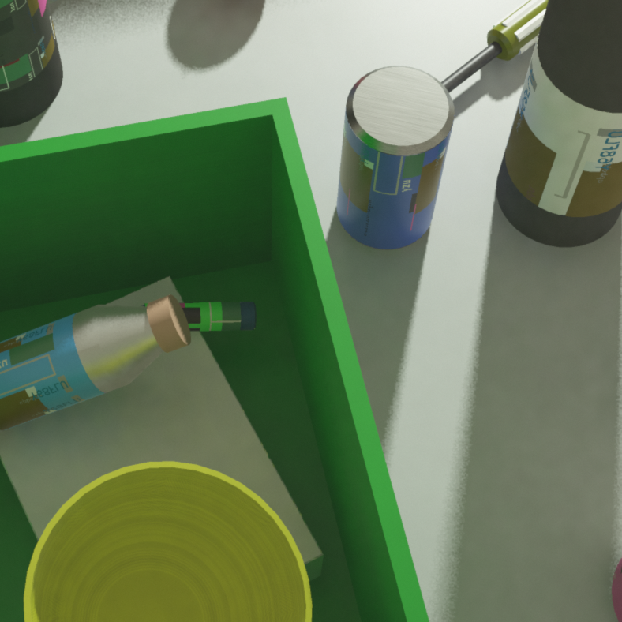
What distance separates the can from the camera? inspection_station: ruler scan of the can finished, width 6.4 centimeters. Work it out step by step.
True span ≈ 6.4 cm (your figure)
Endpoints: (342, 147), (443, 167)
Span in the image = √((443 - 342)² + (167 - 147)²) = 103 px
Focal length ≈ 1310 px
Depth = focal length × true span / span in the image = 1310 × 6.4 / 103 = 81.4 cm
